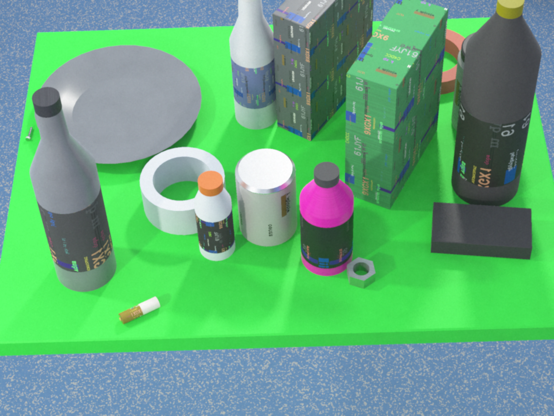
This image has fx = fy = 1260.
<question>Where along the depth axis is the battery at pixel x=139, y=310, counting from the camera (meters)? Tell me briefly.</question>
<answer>I'd estimate 1.53 m.</answer>
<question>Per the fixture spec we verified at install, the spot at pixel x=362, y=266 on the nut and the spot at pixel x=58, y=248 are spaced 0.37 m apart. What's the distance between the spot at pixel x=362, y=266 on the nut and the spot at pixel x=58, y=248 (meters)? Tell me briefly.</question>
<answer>I get 0.37 m.</answer>
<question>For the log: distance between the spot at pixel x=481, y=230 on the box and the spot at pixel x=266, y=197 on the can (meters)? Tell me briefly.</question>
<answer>Straight line: 0.27 m.</answer>
